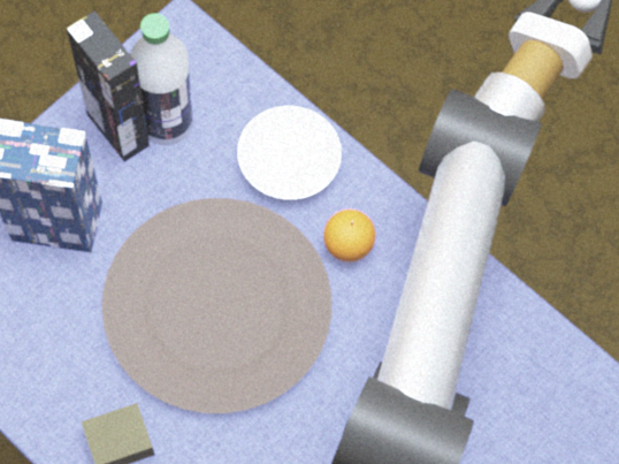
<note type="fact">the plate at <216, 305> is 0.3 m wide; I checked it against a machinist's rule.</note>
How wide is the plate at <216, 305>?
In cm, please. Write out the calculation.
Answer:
Physical span = 30.0 cm (given)
No estimate is needed, so the answer is 30.0 cm.
